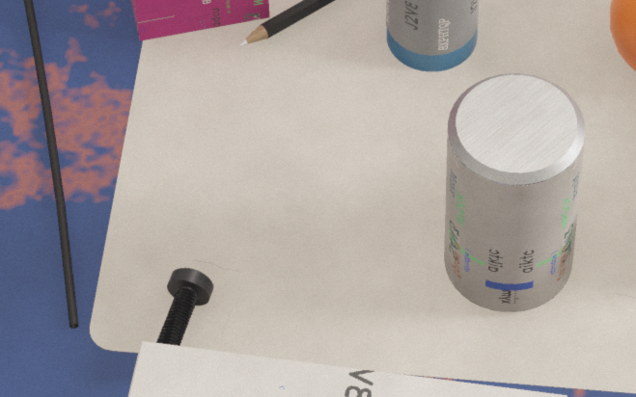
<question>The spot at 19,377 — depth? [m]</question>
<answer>1.35 metres</answer>
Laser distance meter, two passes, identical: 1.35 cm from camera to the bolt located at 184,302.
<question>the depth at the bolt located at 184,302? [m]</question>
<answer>It looks closer to 1.35 metres, so I'd double-check that 1.35 cm.</answer>
